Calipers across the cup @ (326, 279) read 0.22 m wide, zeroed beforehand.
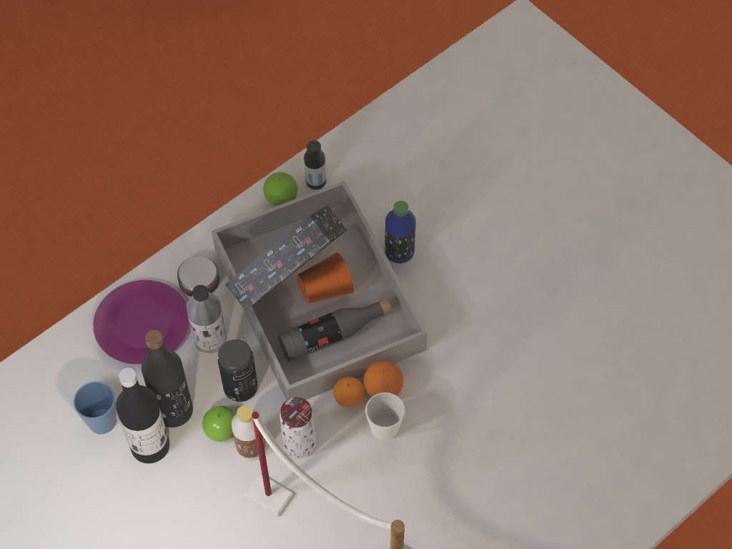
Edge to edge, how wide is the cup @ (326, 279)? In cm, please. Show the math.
Real span ≈ 22.0 cm (from the question)
No estimate is needed, so the answer is 22.0 cm.
